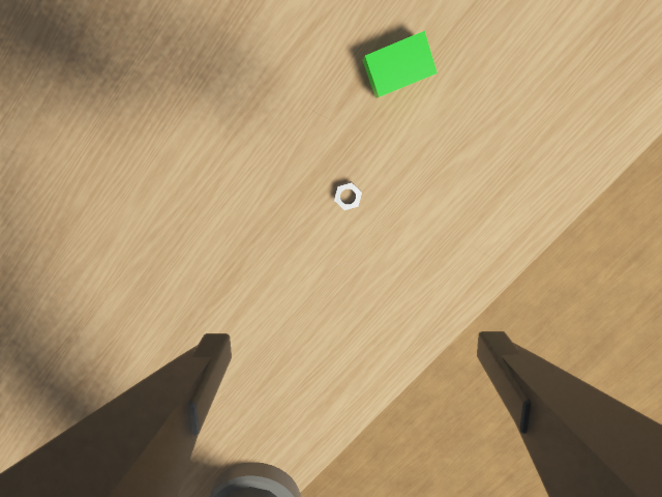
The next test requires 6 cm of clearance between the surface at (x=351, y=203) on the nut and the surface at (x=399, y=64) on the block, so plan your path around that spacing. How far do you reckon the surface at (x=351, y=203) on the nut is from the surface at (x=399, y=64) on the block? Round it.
11 cm
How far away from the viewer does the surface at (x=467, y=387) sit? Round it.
119 cm
